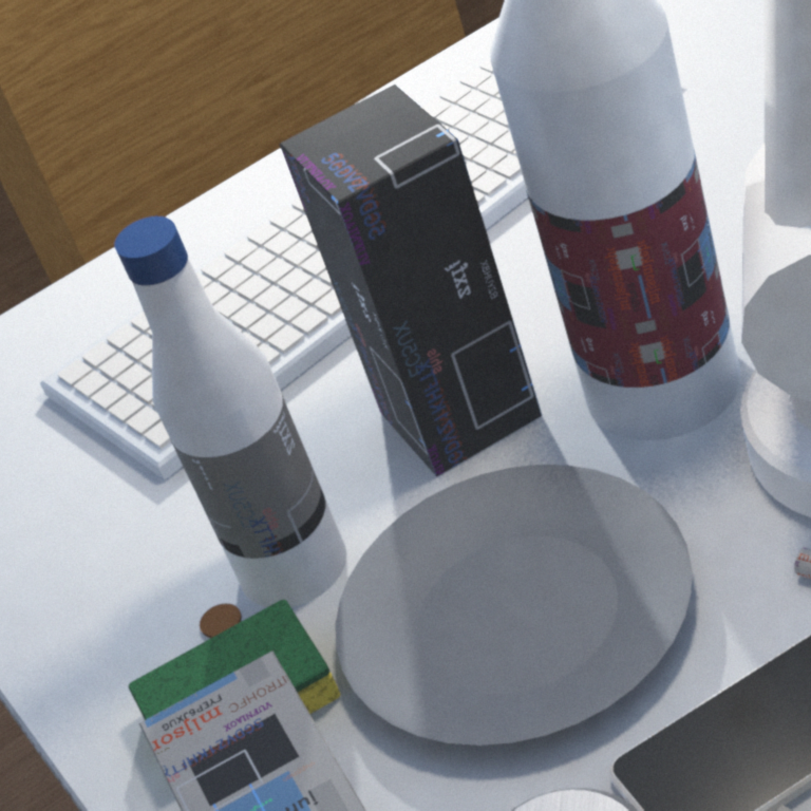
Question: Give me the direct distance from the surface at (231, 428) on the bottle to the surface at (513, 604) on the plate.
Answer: Around 170 millimeters.

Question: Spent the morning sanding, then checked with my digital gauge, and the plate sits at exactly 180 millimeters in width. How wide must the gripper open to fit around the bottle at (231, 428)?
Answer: 57 millimeters wide.

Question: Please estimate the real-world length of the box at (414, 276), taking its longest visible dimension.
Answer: 202 millimeters.

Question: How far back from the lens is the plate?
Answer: That's 1013 millimeters.

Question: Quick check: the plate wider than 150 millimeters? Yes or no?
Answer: yes

